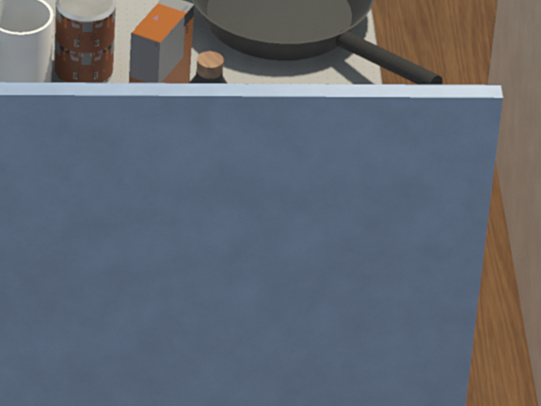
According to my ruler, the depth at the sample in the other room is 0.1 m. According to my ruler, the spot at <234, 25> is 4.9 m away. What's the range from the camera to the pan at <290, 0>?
Relative to the camera, the pan at <290, 0> sits at a depth of 4.95 m.
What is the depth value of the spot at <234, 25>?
The z-distance from the camera to the spot at <234, 25> is 4.9 m.
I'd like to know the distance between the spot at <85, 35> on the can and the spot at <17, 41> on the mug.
Going straight from the spot at <85, 35> on the can to the spot at <17, 41> on the mug covers 0.09 m.
